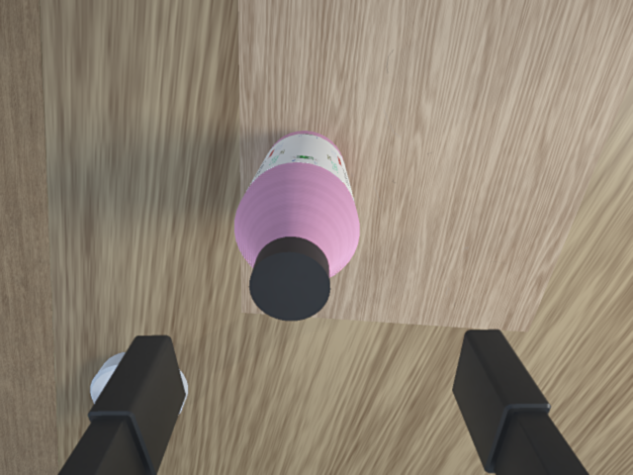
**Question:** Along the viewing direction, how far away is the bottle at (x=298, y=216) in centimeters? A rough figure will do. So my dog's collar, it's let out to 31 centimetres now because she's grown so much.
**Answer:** 15 centimetres.

